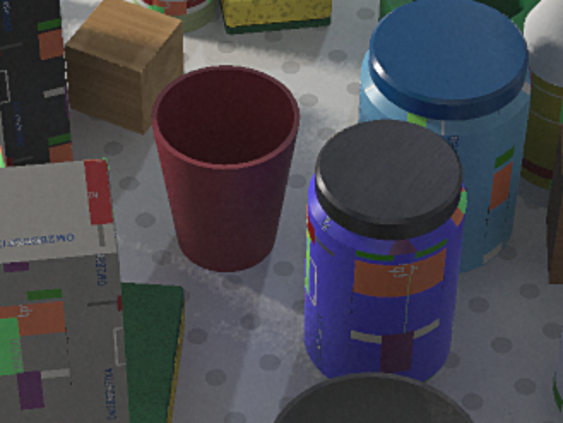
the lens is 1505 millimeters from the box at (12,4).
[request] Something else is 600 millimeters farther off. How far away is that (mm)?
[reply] Going by the figure you gave, it's 2105 millimeters.
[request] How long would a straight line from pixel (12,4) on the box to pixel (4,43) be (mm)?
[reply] It comes to 35 millimeters.
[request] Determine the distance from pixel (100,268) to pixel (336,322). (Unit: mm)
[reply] I get 301 millimeters.
